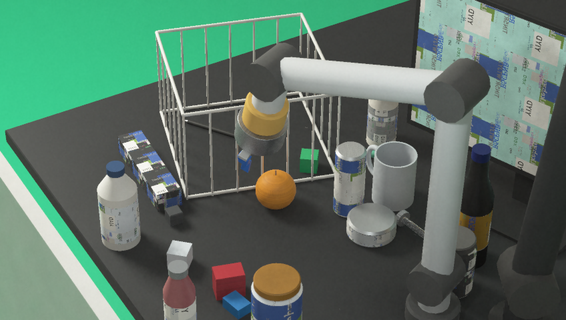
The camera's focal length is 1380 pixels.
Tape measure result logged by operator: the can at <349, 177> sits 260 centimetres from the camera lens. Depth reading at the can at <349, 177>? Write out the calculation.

Depth = 260.0 cm (from the question)
There's nothing to calculate: the depth is 260.0 cm.
